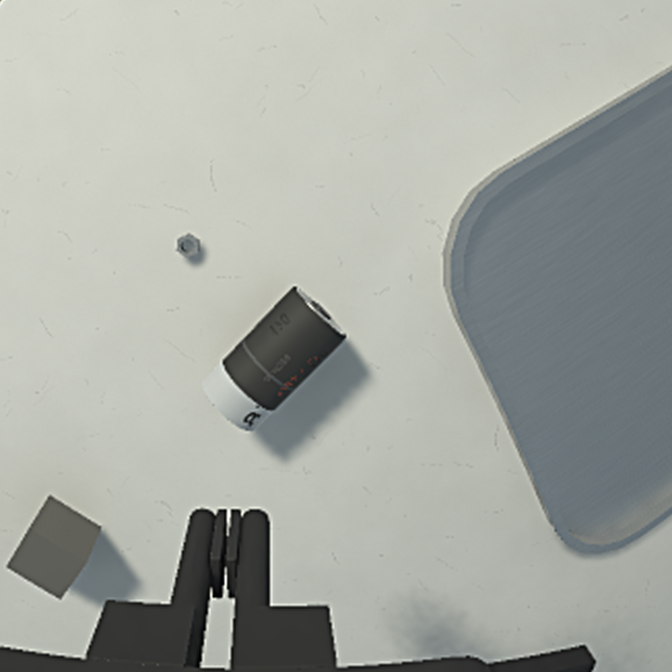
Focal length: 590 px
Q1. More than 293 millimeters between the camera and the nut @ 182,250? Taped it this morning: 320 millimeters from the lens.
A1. yep

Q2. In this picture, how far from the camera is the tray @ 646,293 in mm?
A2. about 369 millimeters

